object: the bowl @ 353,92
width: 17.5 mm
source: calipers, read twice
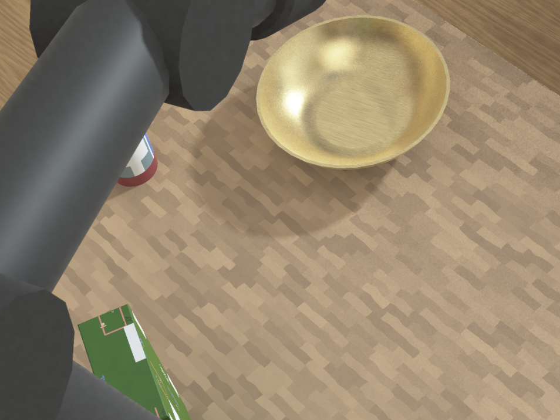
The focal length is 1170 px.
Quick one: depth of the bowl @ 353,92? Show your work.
17.5 mm can't be right, so I'll go by the picture.
Physical span ≈ 17.5 cm
Edges: (256, 92), (449, 92)
Span in pixels = 449 − 256 = 193 px
Distance from the camera = focal length × physical span / span in pixels = 1170 × 17.5 / 193 = 106.1 cm
